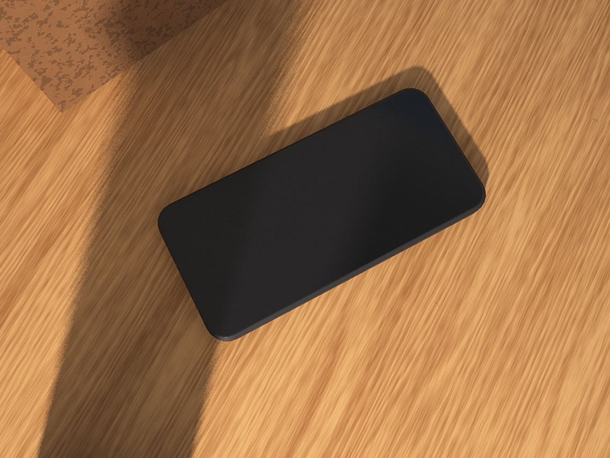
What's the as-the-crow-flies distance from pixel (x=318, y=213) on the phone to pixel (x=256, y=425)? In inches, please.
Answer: Approximately 3.8 in.
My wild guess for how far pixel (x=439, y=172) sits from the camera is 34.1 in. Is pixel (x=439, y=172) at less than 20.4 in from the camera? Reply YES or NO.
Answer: YES.
